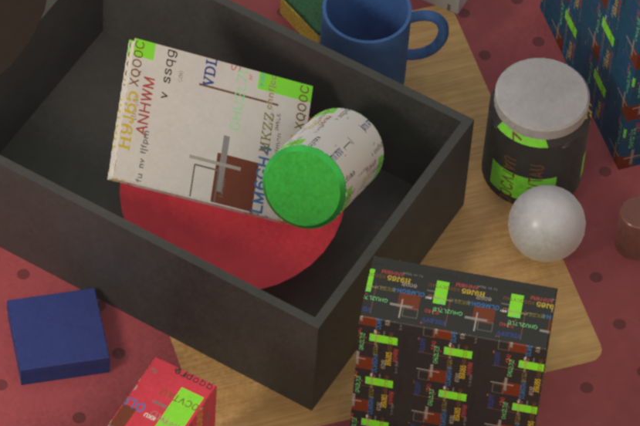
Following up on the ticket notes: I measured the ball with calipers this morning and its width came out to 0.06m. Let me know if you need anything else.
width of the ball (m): 0.06
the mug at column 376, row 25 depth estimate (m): 3.17
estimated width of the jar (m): 0.08
